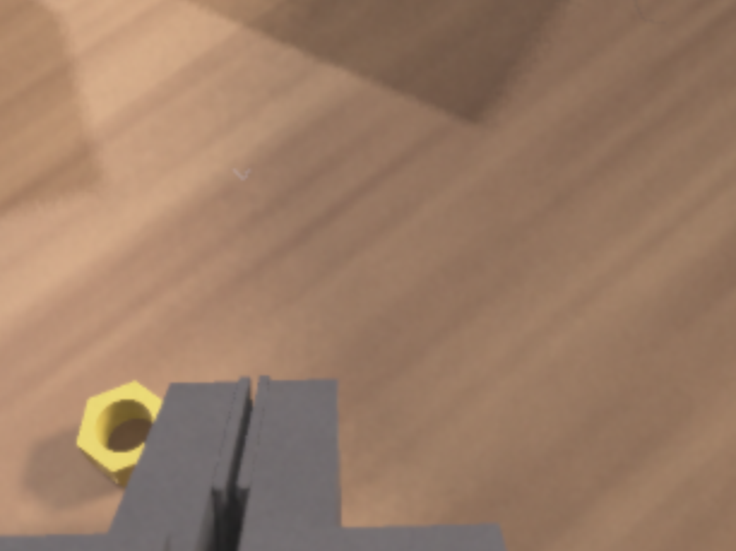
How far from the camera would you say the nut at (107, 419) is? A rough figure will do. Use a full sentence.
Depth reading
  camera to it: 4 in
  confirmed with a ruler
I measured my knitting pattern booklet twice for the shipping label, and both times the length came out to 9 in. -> The depth of the nut at (107, 419) is 4 in.
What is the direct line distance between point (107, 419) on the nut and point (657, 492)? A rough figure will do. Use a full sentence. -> The vector from point (107, 419) on the nut to point (657, 492) has a length of 2 in.
